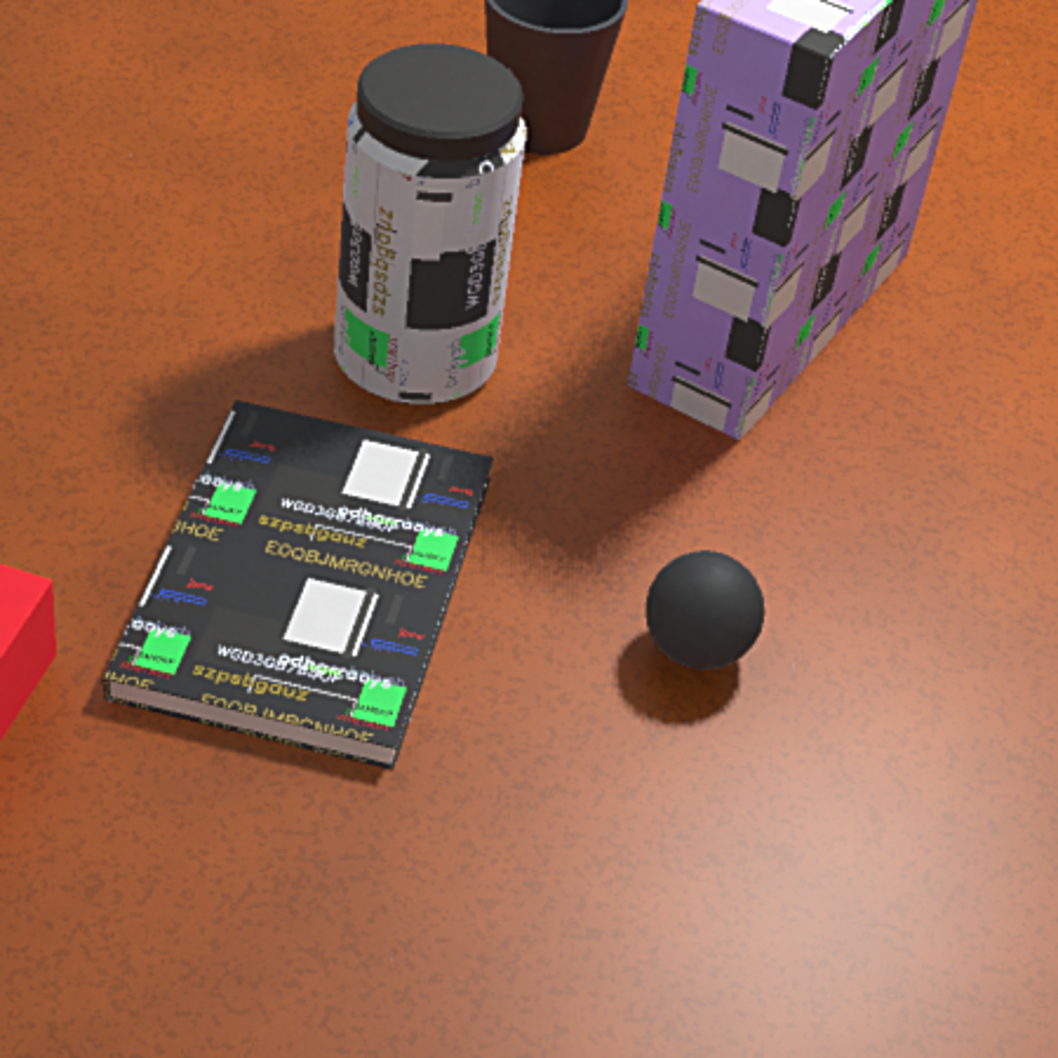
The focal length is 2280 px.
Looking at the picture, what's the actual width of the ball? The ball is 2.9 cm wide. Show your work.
True size = 2.9 cm (from the question)
So the width is 2.9 cm.
